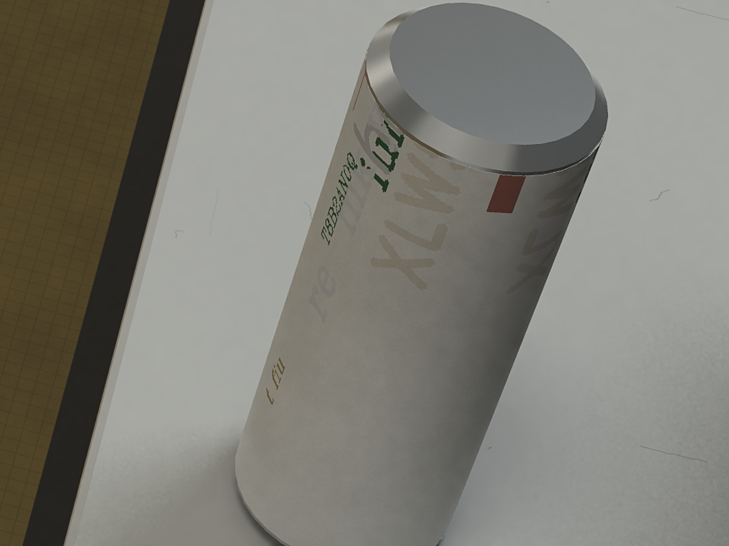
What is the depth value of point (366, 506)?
756 millimeters

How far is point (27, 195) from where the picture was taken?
2094 millimeters

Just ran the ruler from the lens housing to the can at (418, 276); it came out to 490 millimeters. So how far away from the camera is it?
490 millimeters

